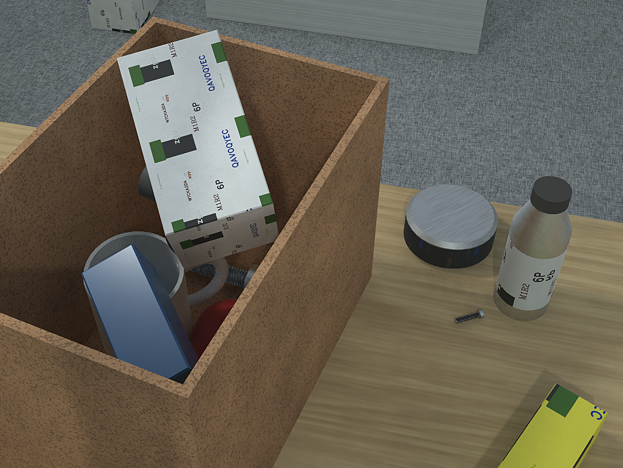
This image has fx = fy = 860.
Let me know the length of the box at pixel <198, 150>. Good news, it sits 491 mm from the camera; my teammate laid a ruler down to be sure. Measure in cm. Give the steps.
Distance from the camera = 49.1 cm (as stated)
Edge pixels: (168, 43), (229, 255)
Size in the image = √((229 − 168)² + (255 − 43)²) = 221 px
Physical size = distance from the camera × size in the image / focal length = 49.1 × 221 / 860 = 12.6 cm
